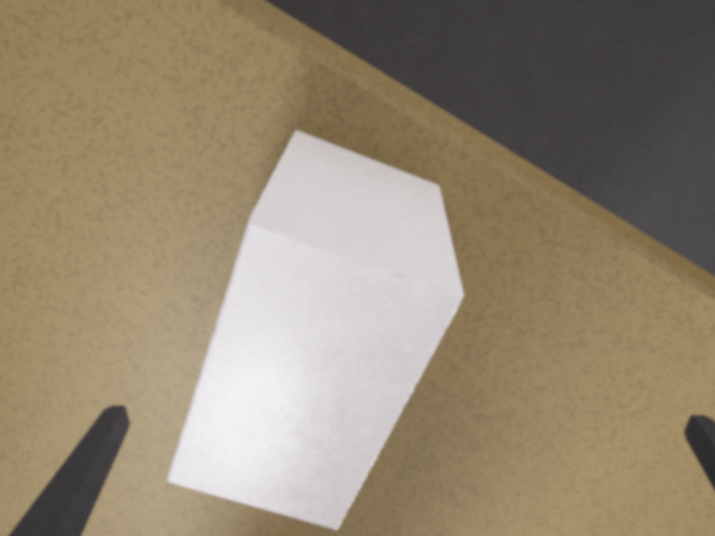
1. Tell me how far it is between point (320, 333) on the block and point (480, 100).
About 813 millimetres.
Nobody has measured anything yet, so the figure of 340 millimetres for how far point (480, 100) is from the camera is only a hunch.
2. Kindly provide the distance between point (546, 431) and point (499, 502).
About 38 millimetres.
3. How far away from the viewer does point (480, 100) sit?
About 868 millimetres.
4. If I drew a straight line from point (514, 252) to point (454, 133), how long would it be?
About 40 millimetres.
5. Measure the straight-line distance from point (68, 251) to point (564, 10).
About 801 millimetres.
